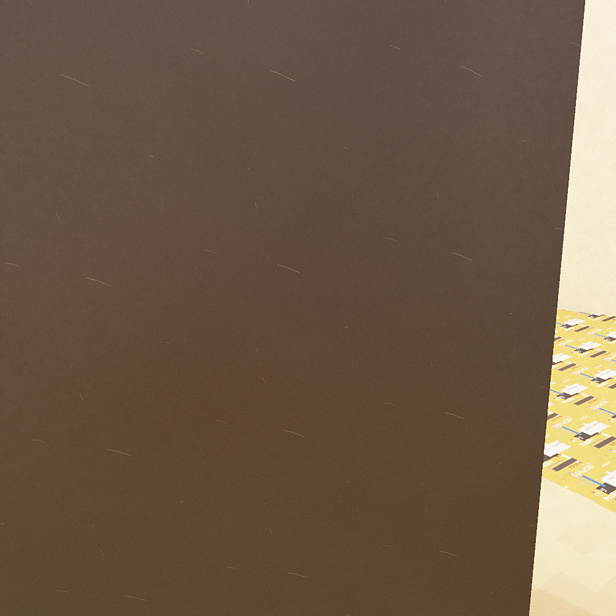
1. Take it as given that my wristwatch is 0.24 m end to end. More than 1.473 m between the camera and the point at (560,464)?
yes
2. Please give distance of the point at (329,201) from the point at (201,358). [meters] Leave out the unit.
0.087
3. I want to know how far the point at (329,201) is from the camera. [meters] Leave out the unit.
0.3
